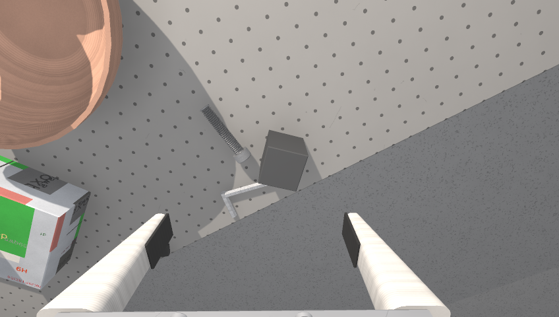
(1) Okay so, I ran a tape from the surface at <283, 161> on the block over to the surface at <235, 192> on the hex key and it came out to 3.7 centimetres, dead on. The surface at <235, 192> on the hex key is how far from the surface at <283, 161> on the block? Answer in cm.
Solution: 3.7 centimetres.
